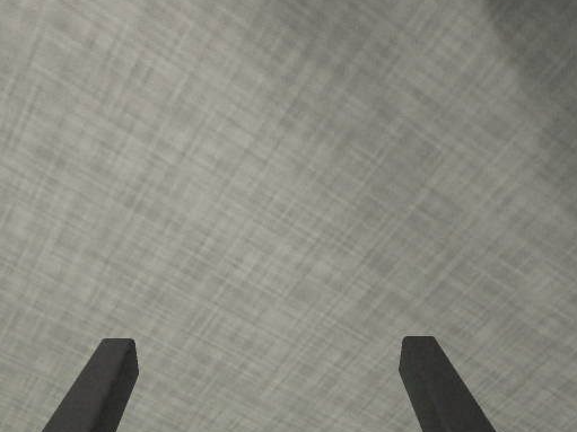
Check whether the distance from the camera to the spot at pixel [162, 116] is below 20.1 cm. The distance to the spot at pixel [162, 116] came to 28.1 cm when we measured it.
No
